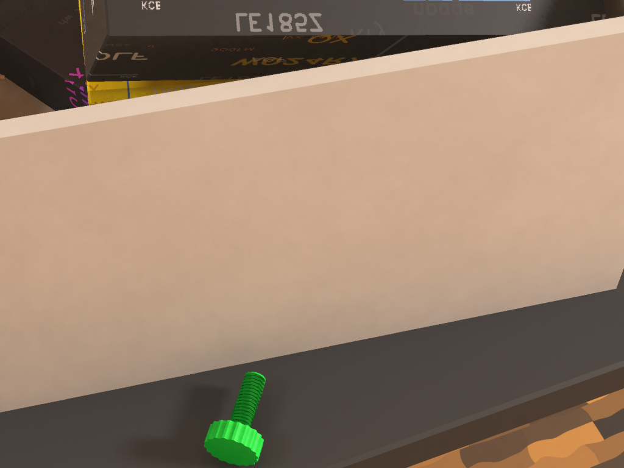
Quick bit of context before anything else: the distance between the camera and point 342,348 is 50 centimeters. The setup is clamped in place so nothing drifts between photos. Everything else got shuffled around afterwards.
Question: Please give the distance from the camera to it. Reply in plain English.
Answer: Seen from the camera, point 342,348 lies at a depth of 50 centimeters.

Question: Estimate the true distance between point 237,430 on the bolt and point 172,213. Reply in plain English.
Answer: The straight-line distance between point 237,430 on the bolt and point 172,213 is 10.3 centimeters.

